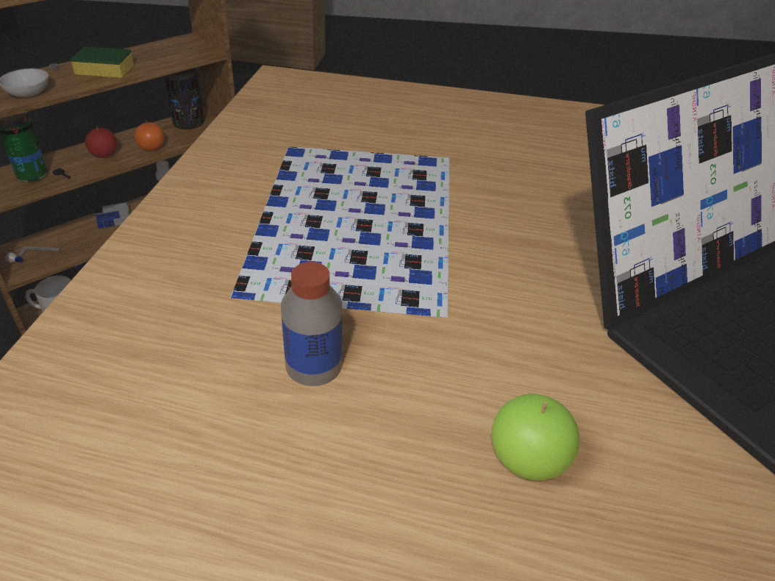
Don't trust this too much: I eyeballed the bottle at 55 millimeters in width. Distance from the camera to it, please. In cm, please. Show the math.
Real size ≈ 4.8 cm
Edges: (281, 323), (342, 323)
Size in the image = 342 − 281 = 61 px
Focal length ≈ 660 px
Depth = focal length × real size / size in the image = 660 × 4.8 / 61 = 51.9 cm
